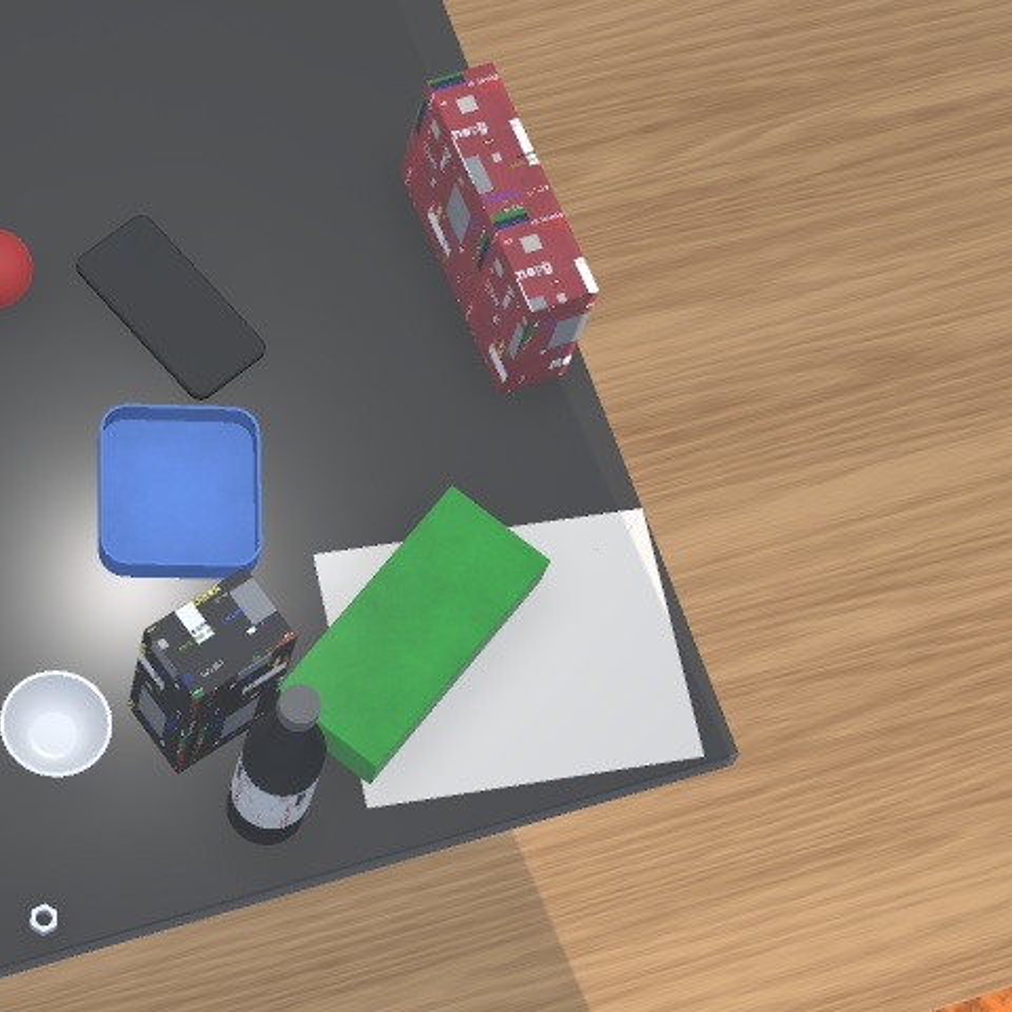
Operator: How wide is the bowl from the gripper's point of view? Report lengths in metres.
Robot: 0.08 metres
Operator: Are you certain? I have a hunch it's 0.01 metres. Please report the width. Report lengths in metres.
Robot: 0.08 metres
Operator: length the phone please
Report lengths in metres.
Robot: 0.16 metres
